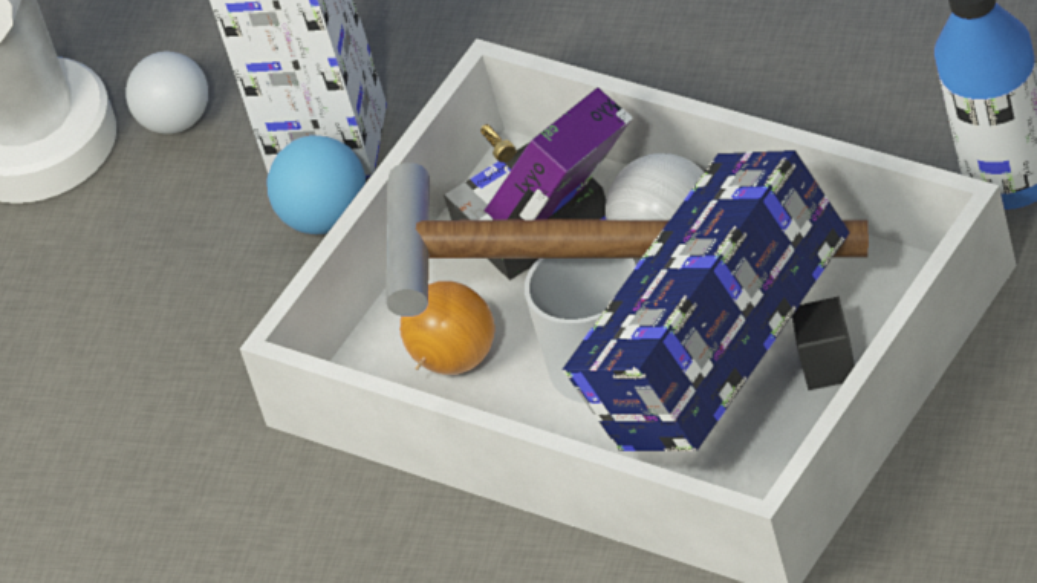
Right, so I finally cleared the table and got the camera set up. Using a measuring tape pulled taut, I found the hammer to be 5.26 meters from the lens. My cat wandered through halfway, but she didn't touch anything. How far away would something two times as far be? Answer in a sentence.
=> That comes to 10.52 meters.
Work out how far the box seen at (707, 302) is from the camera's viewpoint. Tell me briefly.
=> Depth: 5.13 meters.
